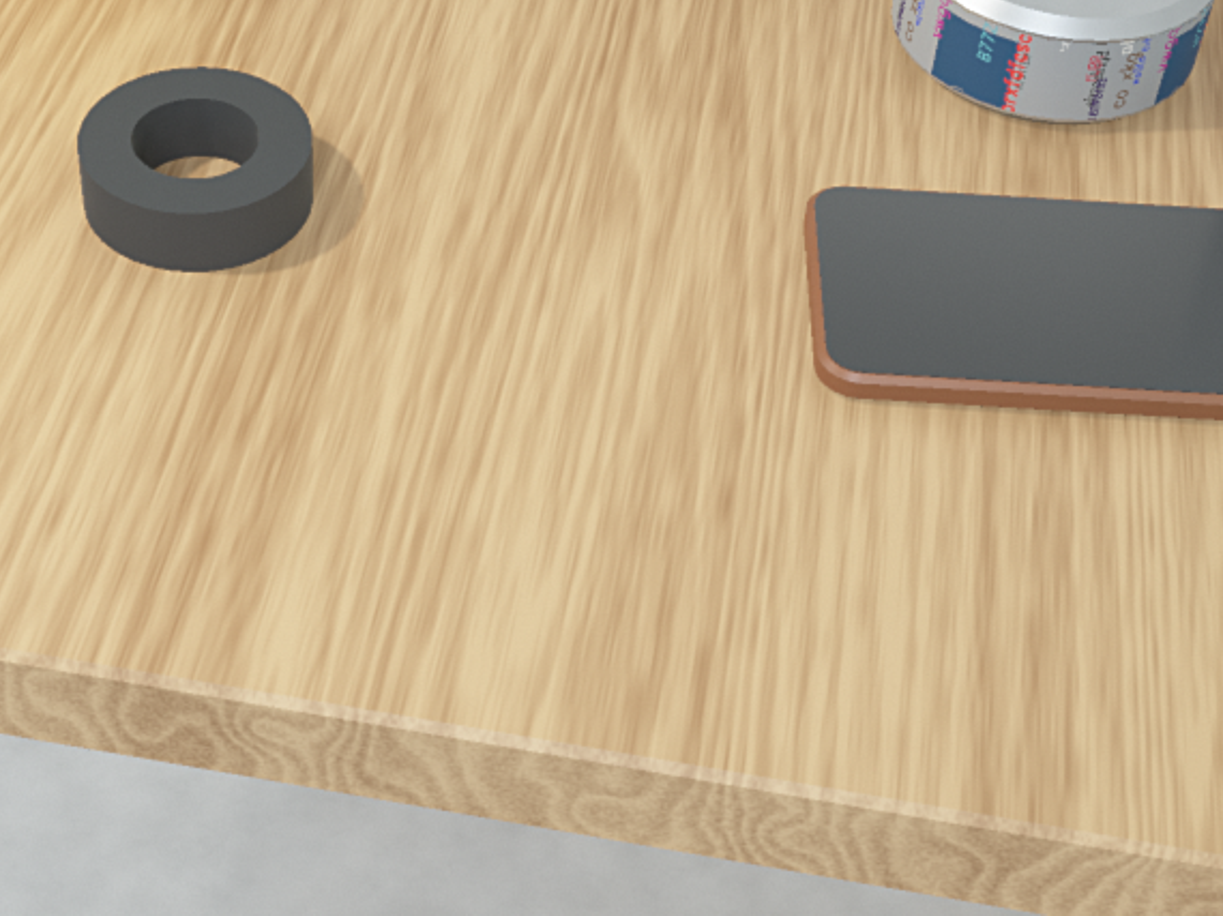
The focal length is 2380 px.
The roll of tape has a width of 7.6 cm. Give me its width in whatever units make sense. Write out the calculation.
Actual size ≈ 7.6 cm, as given
Answer: 7.6 cm
